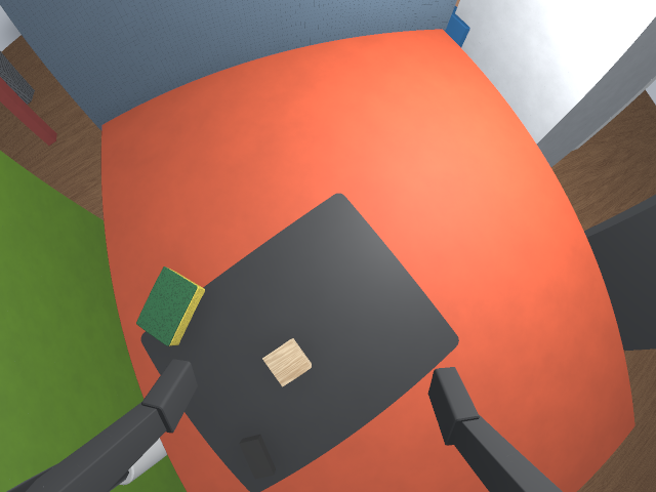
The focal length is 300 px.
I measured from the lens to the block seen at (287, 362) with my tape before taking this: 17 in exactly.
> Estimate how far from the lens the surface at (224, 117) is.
About 24.2 in
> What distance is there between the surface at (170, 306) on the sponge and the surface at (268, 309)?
About 6.7 in
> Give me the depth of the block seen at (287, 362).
17 in
